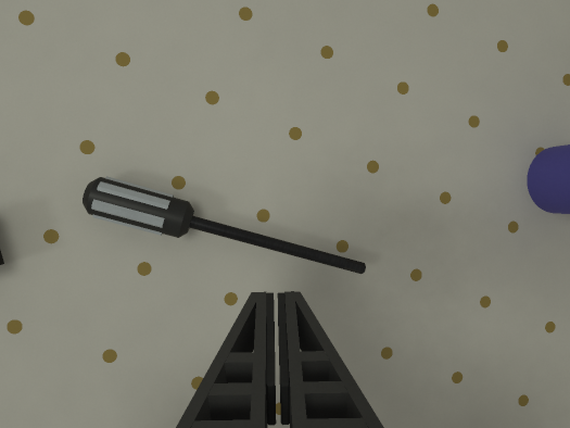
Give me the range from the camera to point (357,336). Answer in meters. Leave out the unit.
0.183
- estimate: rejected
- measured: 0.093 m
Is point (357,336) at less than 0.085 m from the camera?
No.
